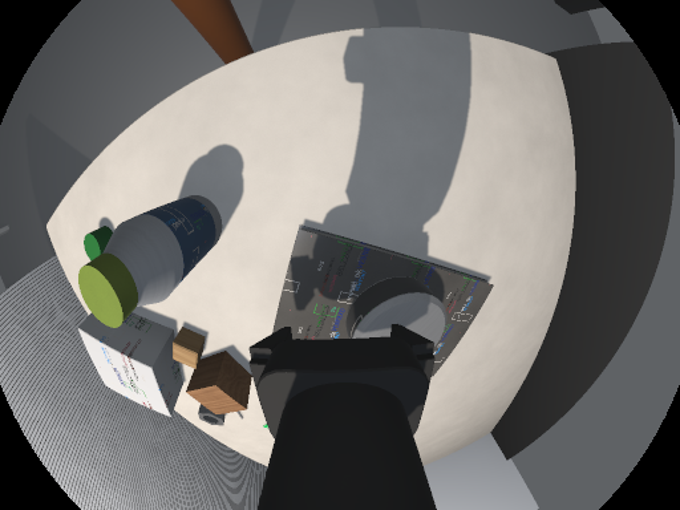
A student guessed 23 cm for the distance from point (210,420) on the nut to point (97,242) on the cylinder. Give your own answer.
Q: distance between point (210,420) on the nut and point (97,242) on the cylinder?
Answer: 29 cm
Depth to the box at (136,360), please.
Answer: 13 cm
